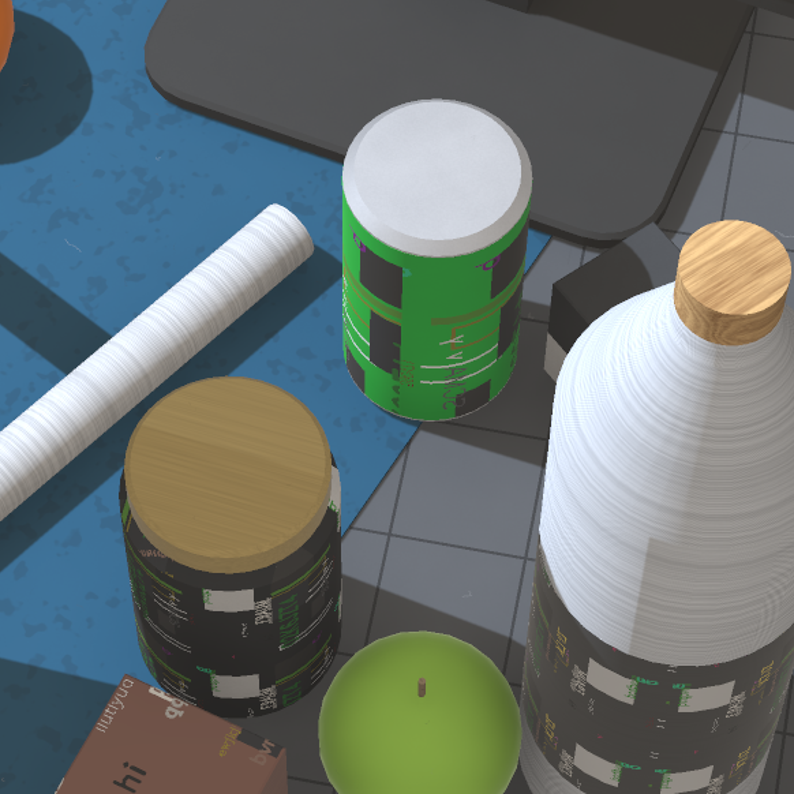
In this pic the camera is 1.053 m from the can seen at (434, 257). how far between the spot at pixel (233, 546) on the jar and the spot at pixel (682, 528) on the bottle 0.178 m.
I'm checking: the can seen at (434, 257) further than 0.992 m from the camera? Yes.
